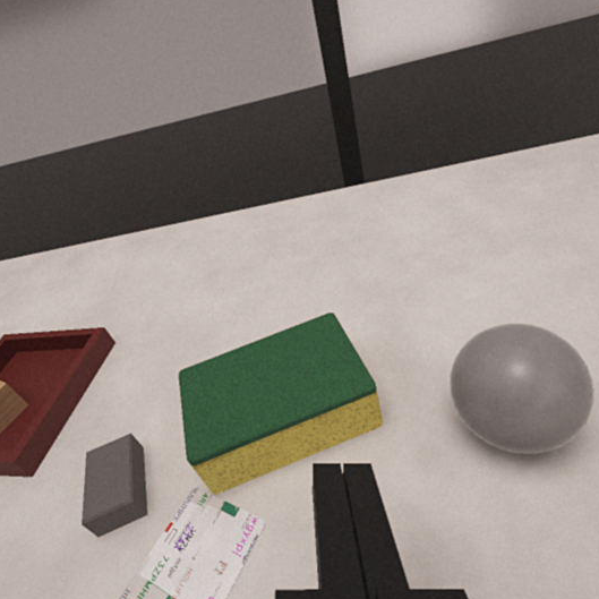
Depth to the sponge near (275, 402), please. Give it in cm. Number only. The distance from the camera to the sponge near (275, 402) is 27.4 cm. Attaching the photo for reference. 27.4
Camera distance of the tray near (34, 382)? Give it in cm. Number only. 41.2
